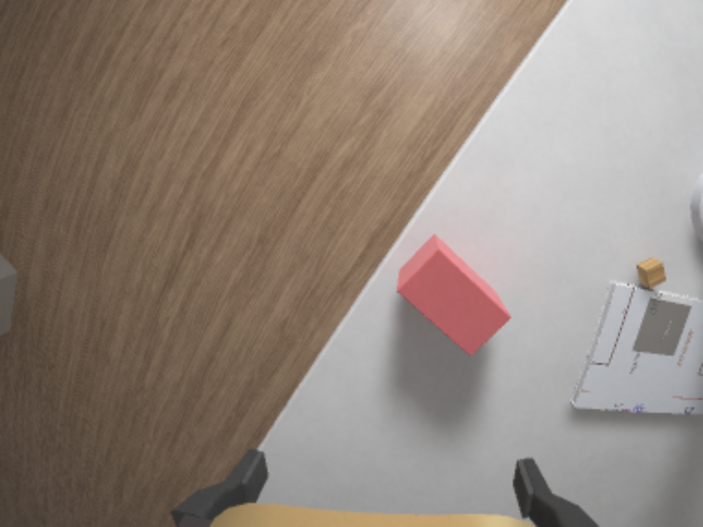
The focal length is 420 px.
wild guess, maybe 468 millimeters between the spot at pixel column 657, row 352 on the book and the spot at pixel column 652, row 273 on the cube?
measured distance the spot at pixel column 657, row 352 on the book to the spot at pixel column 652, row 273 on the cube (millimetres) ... 94
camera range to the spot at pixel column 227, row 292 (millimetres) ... 1177
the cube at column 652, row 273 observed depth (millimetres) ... 317
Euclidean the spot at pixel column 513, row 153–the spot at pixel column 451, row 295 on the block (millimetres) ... 139
